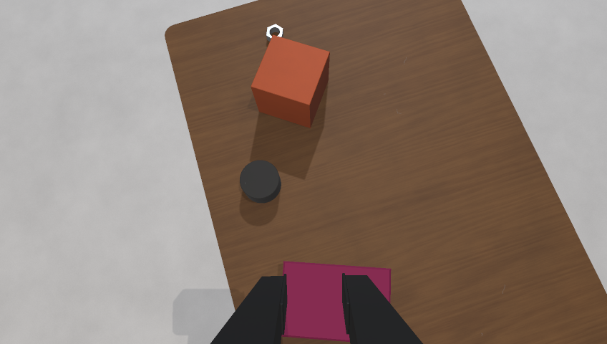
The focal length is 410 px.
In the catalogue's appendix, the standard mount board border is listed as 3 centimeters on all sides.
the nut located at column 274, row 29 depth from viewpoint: 43 centimeters
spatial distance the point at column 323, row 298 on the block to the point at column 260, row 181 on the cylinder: 11 centimeters
